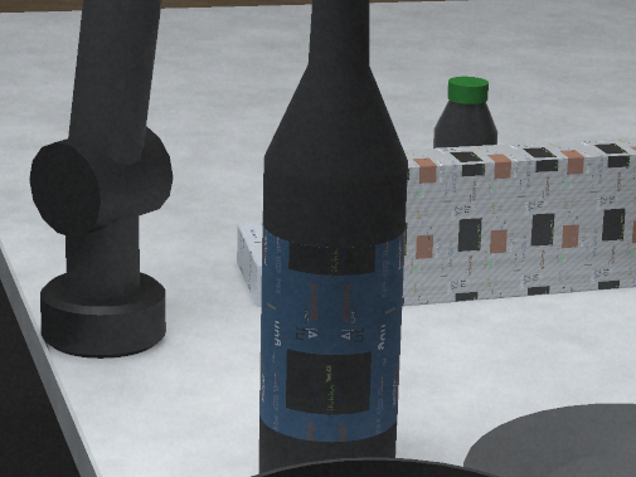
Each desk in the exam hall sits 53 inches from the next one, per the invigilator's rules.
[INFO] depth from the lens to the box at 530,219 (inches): 54
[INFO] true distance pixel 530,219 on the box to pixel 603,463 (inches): 11
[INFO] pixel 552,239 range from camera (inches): 55
